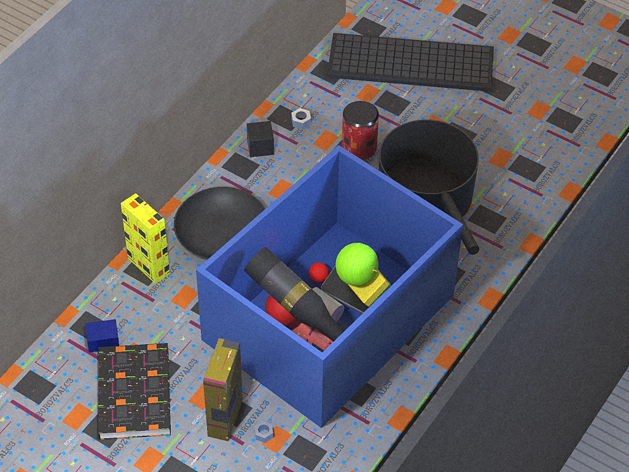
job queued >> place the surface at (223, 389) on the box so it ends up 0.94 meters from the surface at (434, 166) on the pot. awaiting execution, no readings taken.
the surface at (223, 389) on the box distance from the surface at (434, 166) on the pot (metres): 0.8
